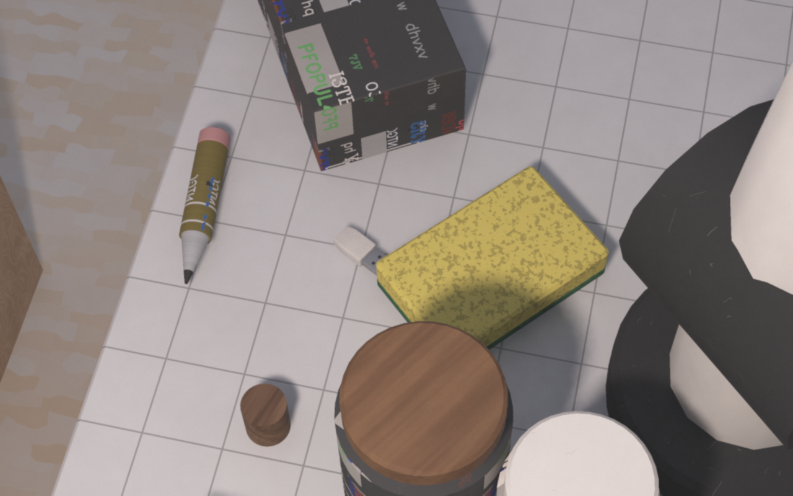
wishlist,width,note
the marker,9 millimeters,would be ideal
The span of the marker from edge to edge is 18 millimeters.
